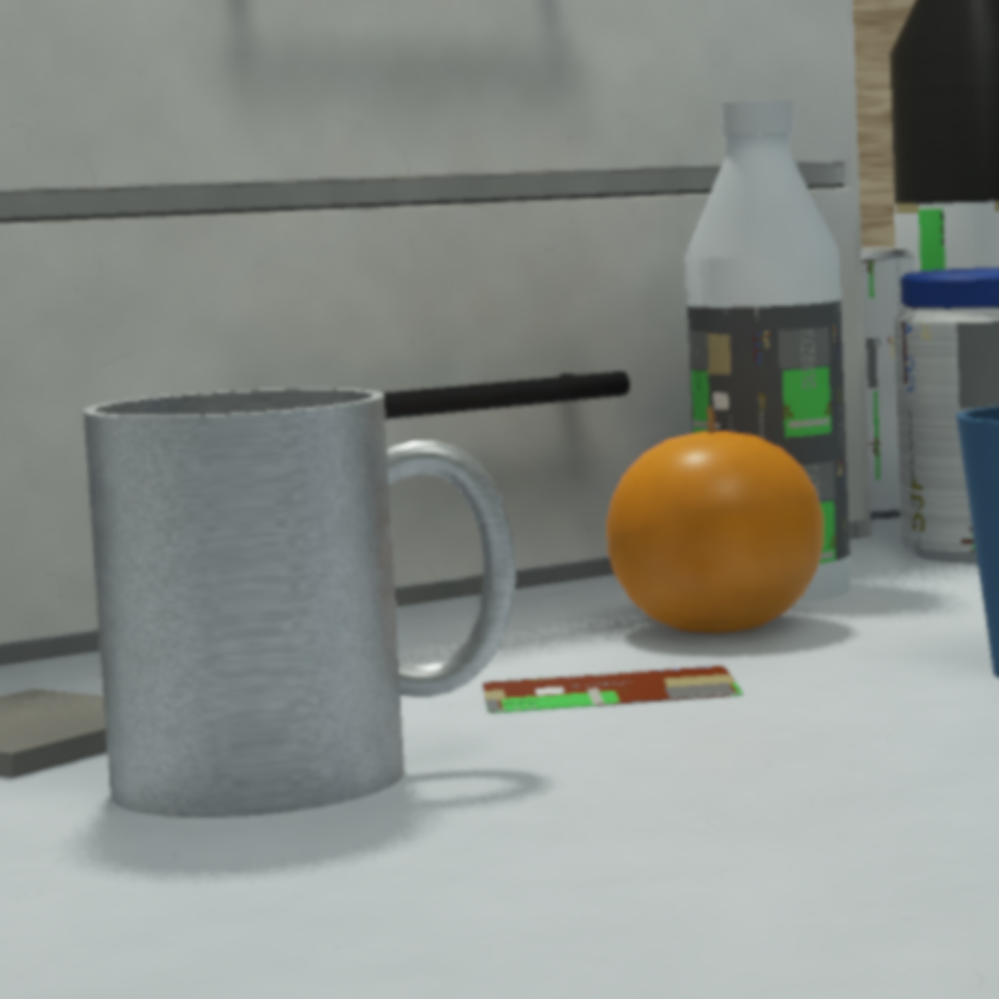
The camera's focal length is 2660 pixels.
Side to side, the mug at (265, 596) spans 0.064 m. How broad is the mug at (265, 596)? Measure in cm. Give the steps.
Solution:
True size = 6.4 cm (from the question)
So the width is 6.4 cm.
